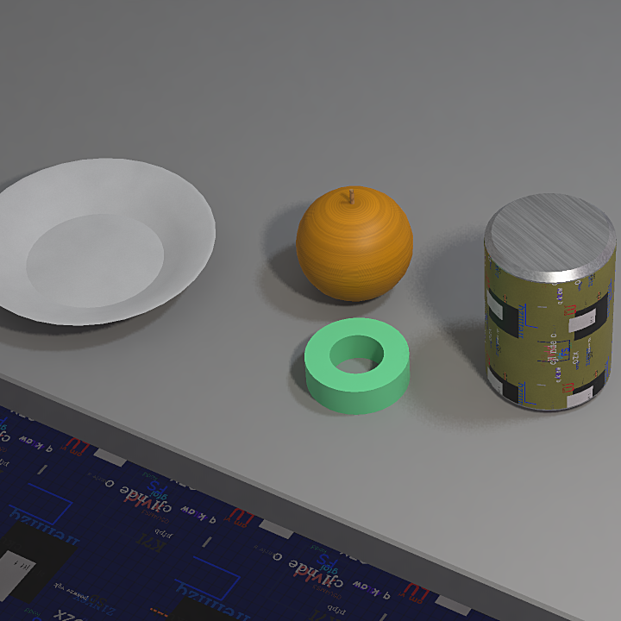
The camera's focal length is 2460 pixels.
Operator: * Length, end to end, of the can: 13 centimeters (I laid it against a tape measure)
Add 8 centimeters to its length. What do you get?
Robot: 21 centimeters
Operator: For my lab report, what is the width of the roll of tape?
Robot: around 6 centimeters
